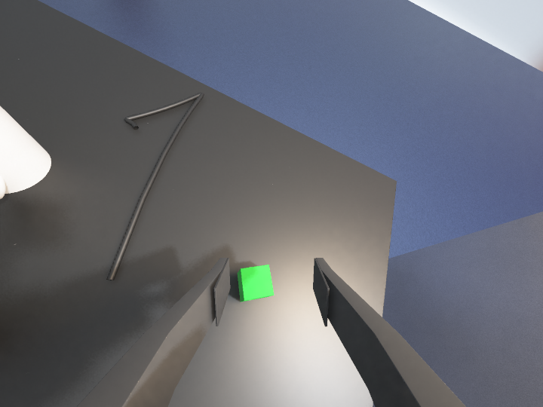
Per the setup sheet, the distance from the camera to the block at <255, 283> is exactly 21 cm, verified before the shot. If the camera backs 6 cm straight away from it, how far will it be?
27 cm
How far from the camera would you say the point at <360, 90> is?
176 cm
